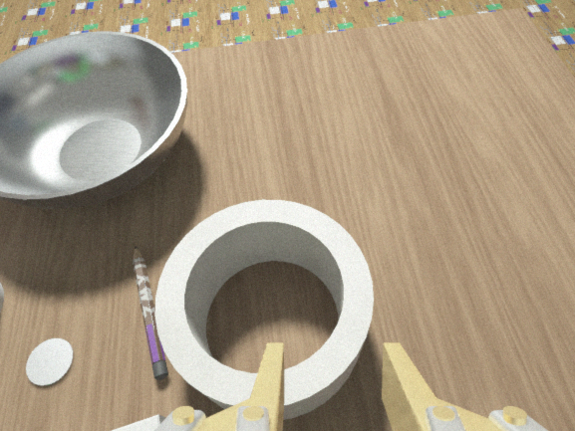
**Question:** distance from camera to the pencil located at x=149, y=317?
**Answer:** 24 cm

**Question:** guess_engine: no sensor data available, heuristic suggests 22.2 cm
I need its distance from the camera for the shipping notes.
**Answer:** 24 cm

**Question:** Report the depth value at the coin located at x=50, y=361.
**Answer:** 23.5 cm

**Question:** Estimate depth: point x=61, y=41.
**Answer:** 31.2 cm

